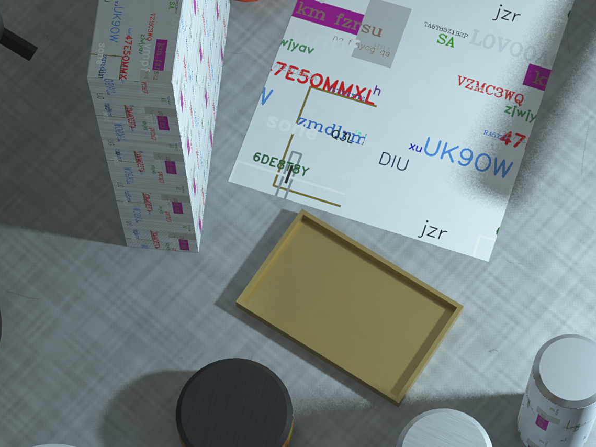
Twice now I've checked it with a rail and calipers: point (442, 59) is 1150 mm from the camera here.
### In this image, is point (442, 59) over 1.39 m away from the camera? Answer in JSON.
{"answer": false}

